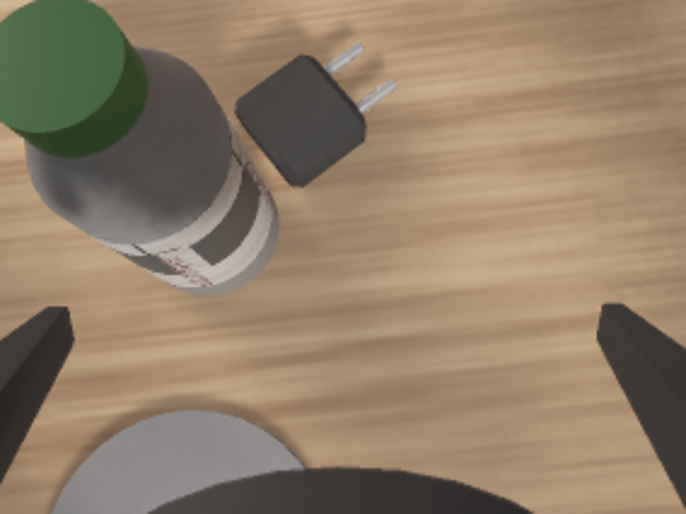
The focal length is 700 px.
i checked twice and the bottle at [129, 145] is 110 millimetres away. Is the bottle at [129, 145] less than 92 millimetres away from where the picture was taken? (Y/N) N
